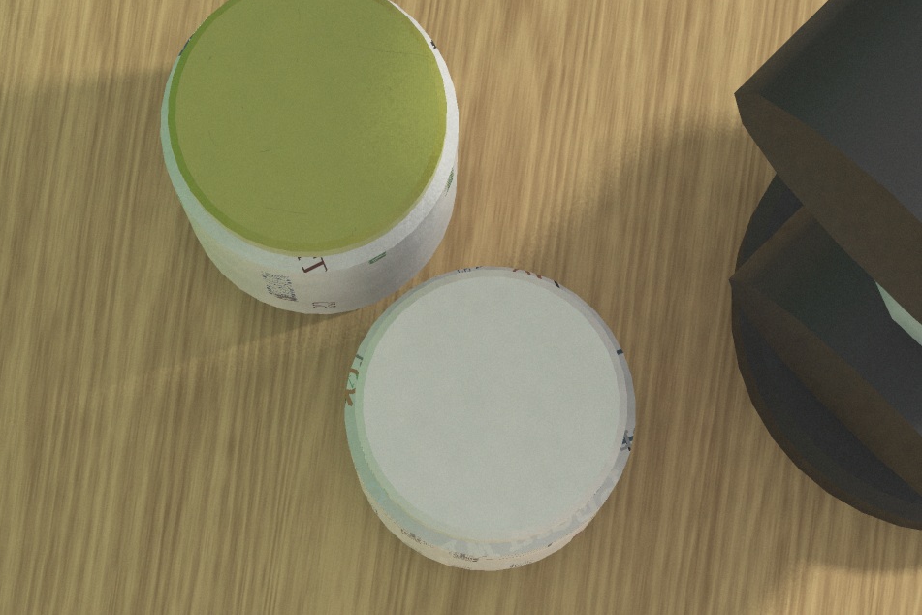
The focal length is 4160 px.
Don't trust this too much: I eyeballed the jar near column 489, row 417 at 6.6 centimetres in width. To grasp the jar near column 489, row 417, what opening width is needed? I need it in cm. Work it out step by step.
Depth ≈ 101.1 cm
Edges: (354, 462), (629, 371)
Span in the image = √((629 - 354)² + (462 - 371)²) = 290 px
True span = depth × span in the image / focal length = 101.1 × 290 / 4160 = 7.0 cm
